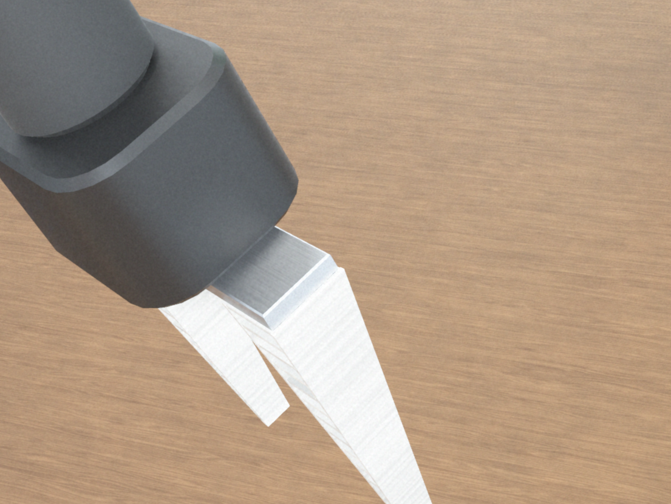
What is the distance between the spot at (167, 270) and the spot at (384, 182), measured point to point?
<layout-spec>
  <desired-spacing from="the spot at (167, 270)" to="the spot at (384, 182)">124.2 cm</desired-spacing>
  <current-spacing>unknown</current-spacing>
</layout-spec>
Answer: About 240.8 cm apart.
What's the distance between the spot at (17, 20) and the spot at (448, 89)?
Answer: It's about 279.3 cm.
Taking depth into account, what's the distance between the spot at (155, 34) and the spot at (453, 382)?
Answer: My estimate is 184.5 cm.
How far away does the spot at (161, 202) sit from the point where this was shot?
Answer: 34 cm, roughly.
